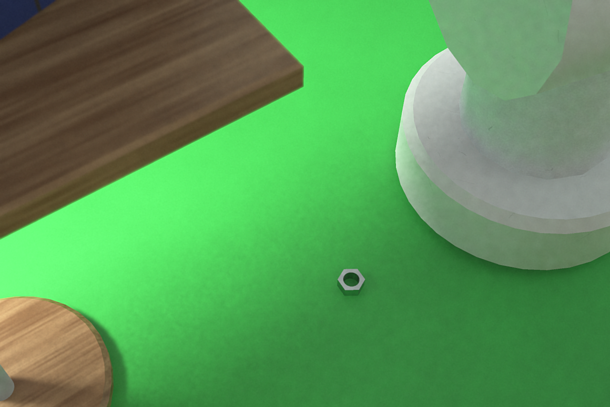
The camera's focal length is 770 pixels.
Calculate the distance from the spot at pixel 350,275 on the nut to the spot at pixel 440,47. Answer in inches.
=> 6 in
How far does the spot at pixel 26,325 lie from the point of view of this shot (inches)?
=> 12 in
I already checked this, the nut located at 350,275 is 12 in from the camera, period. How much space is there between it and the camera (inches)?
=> 12 in
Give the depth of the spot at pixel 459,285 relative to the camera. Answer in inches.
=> 12 in
